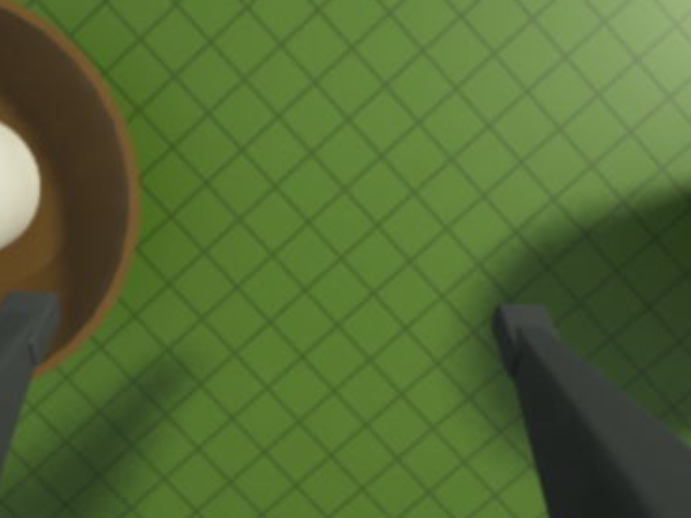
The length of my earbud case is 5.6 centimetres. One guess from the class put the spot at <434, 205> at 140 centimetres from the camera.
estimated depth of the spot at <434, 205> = 23.4 centimetres
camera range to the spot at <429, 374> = 24.2 centimetres
